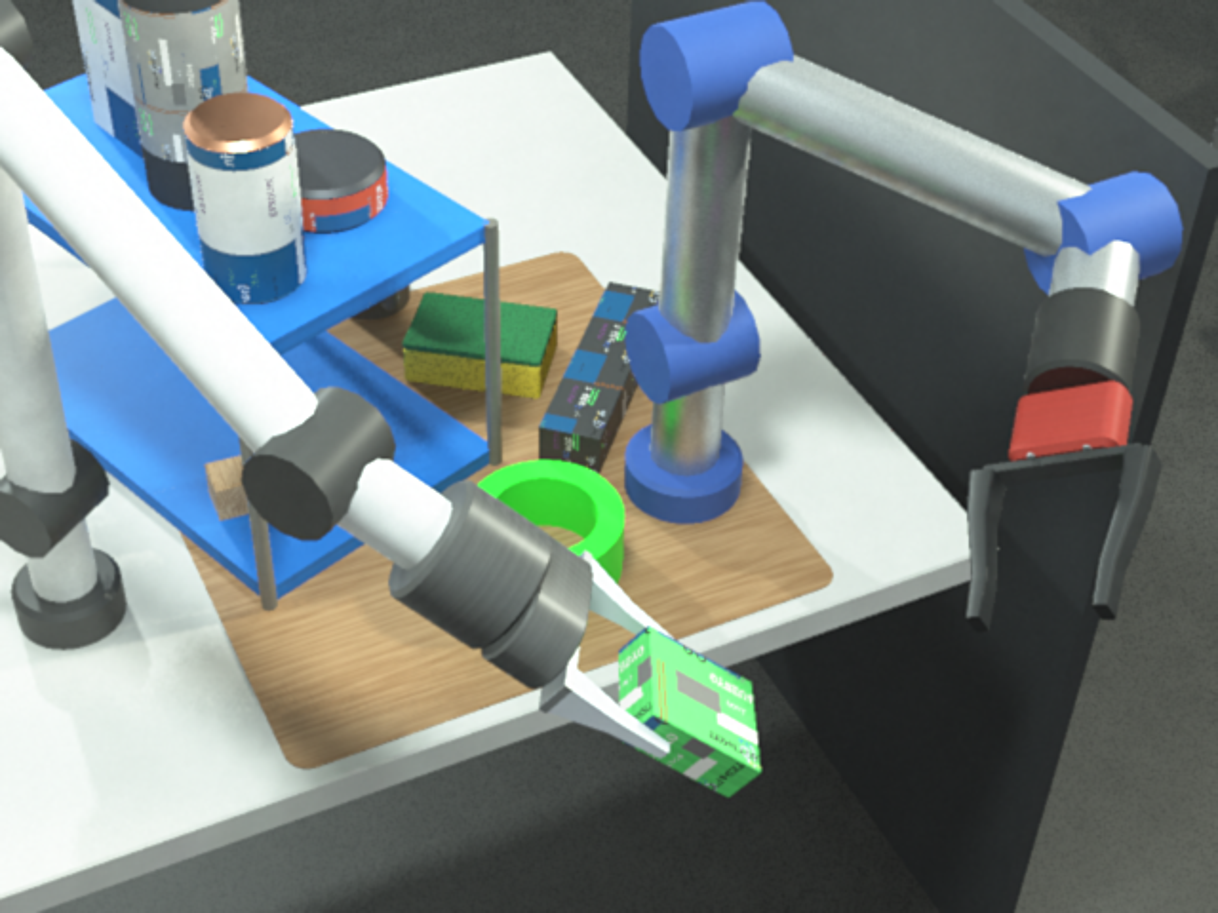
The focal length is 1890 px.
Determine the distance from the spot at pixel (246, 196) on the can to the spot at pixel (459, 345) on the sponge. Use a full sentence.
From the spot at pixel (246, 196) on the can to the spot at pixel (459, 345) on the sponge it is 34.8 cm.
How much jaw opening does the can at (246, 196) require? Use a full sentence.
In reality, the can at (246, 196) is 6.3 cm wide.
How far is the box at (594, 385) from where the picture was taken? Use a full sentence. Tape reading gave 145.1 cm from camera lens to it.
The range from the camera to the box at (594, 385) is 145.1 cm.
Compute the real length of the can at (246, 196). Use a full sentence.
The span of the can at (246, 196) along its longest direction is 13.1 cm.
